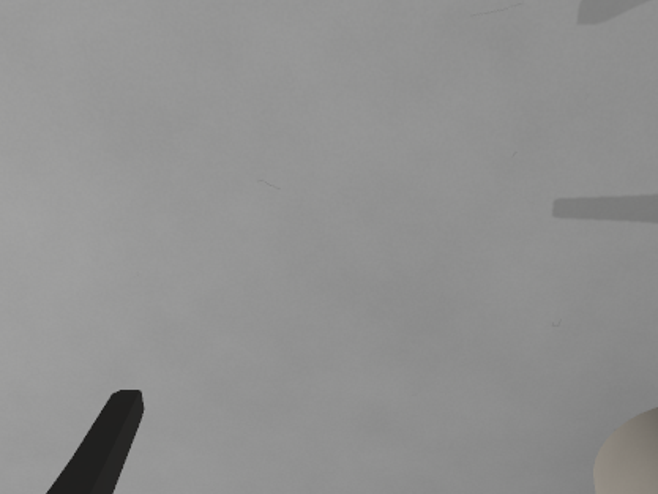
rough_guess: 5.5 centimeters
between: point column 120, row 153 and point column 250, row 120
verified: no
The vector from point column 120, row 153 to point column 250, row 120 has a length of 3.3 centimeters.
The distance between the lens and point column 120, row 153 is 18.9 centimeters.
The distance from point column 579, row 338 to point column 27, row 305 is 14.8 centimeters.
